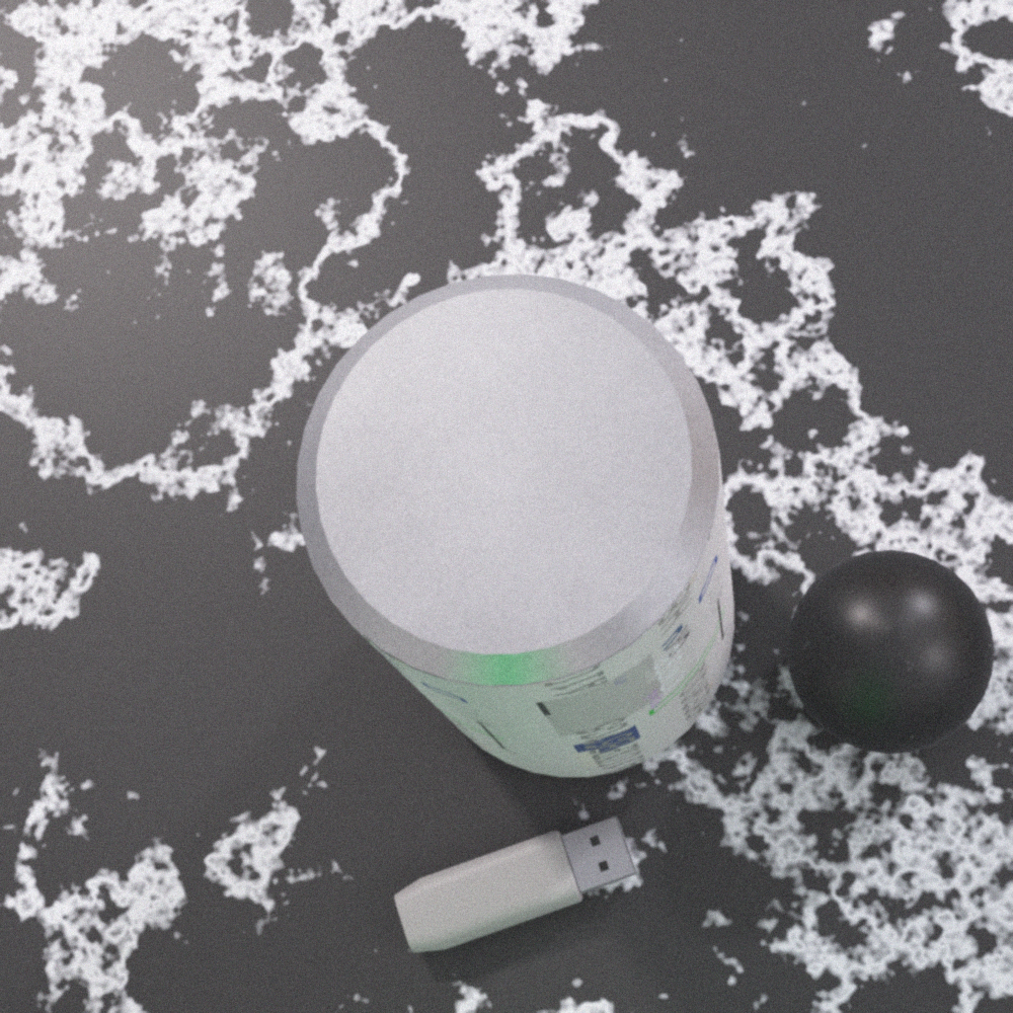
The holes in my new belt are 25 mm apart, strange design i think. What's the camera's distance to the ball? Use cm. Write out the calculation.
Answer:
Real size ≈ 3.9 cm
Opposite edges: (817, 579), (963, 724)
Apparent size = √((963 - 817)² + (724 - 579)²) = 206 px
Focal length ≈ 2030 px
Depth = focal length × real size / apparent size = 2030 × 3.9 / 206 = 38.4 cm
